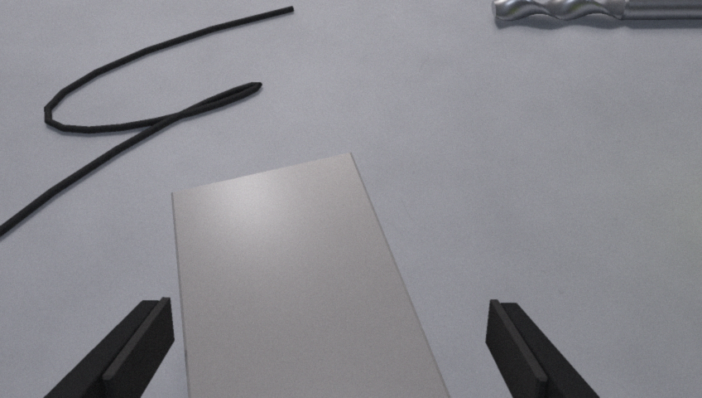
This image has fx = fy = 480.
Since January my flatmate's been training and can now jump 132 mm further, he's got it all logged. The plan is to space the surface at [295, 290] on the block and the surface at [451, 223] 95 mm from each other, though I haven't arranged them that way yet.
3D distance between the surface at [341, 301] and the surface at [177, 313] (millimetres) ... 74
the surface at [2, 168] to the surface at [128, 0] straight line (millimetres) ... 128
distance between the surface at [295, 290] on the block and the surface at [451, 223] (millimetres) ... 84
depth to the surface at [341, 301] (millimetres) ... 110
